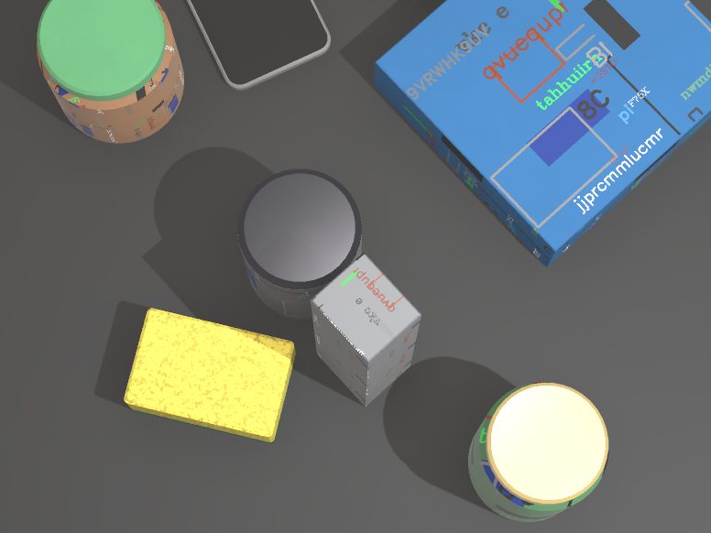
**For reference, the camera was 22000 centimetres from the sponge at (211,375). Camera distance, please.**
22000 centimetres can't be right. It looks like about 111.1 centimetres.

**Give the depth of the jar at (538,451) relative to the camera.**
approximately 101.3 centimetres

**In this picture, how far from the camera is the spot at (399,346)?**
approximately 101.2 centimetres

